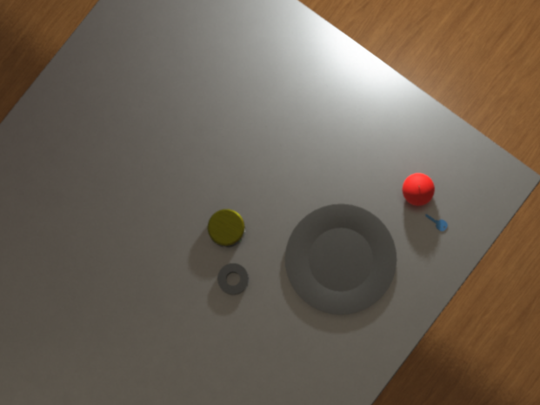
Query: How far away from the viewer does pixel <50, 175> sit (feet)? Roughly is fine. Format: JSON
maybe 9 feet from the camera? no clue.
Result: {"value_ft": 12}
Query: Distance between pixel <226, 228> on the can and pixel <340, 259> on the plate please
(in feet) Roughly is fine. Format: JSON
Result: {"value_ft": 1}
